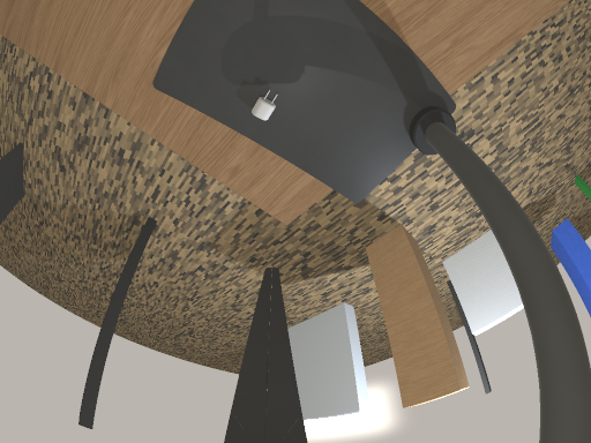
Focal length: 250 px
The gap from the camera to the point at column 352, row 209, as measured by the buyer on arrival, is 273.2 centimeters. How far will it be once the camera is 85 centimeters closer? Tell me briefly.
That comes to 188.2 centimeters.

